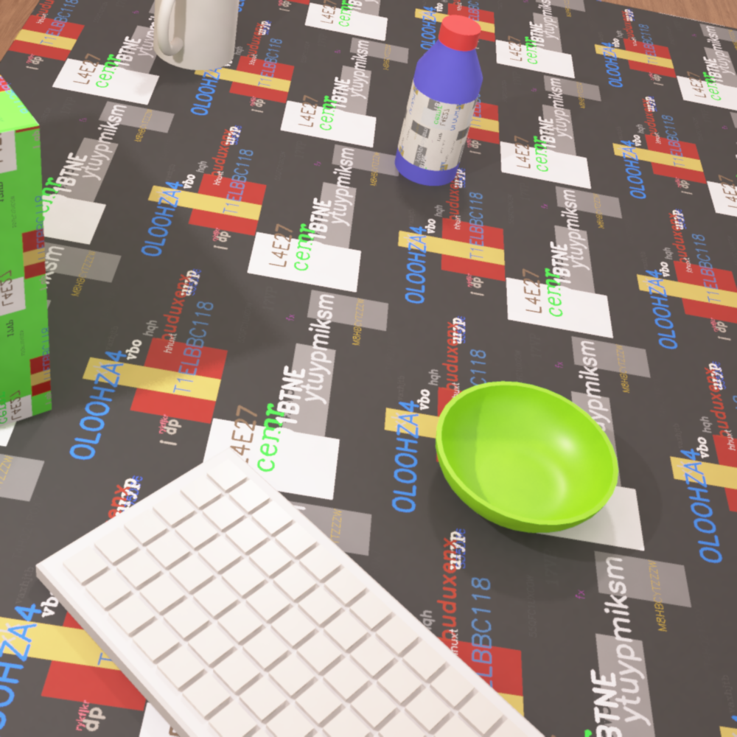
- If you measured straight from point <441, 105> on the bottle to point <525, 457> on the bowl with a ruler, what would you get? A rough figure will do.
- 30 cm.
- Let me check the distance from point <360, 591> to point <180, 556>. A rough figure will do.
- 10 cm.
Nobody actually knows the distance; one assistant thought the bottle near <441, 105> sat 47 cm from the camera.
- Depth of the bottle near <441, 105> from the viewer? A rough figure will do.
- 82 cm.
